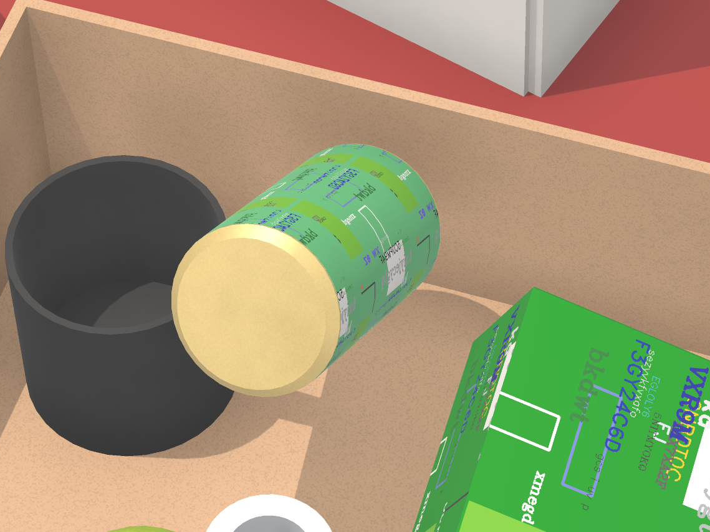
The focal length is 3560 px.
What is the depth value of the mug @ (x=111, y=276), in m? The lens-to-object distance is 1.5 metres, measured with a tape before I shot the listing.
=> 1.5
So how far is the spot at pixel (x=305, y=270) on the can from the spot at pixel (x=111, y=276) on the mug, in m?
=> 0.21
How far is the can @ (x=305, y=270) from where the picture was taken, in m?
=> 1.31
